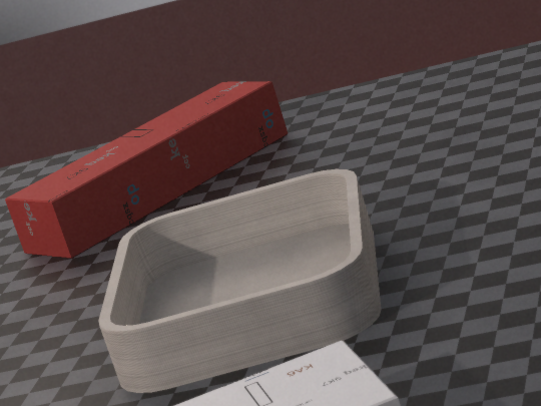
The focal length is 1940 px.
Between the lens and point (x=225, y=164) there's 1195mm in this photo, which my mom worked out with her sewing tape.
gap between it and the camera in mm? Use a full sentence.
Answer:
The camera depth at point (x=225, y=164) is 1195mm.
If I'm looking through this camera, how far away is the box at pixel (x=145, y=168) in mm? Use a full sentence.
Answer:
The box at pixel (x=145, y=168) is at a depth of 1154mm.
